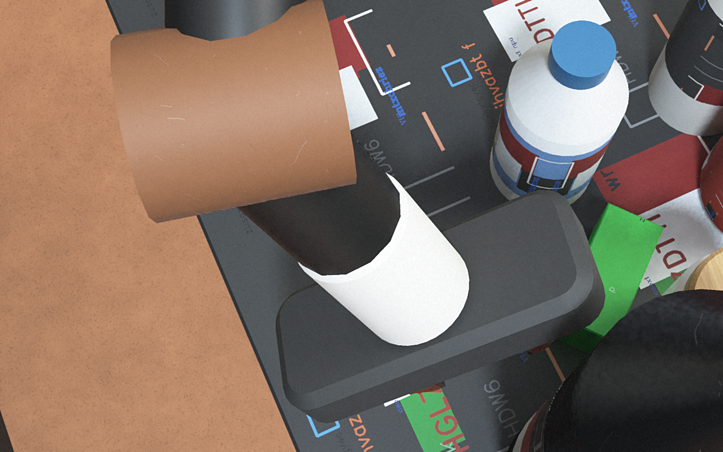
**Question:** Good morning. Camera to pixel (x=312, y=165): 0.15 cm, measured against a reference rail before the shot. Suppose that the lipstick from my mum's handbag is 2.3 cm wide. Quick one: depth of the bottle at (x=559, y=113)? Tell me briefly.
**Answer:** The depth is 49.6 cm.

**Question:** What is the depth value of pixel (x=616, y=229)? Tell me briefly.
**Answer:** Looks like 54.9 cm.

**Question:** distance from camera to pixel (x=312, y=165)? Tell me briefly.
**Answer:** I think there's been a mix-up: it looks like 28.8 cm, not 0.15 cm.

